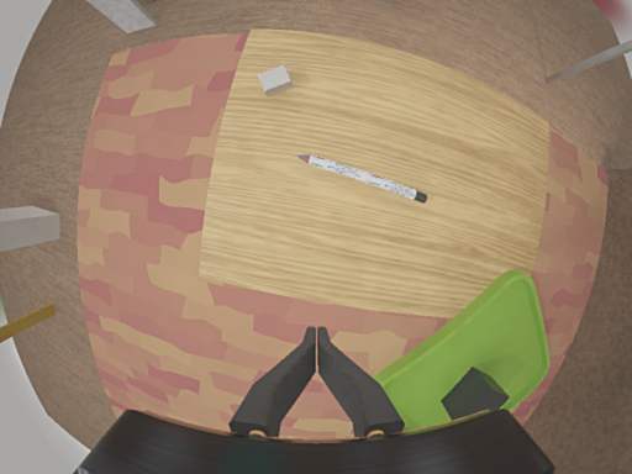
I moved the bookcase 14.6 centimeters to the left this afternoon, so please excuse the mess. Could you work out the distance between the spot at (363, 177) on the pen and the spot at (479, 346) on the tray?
27.1 centimeters
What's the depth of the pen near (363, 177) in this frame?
22.6 centimeters
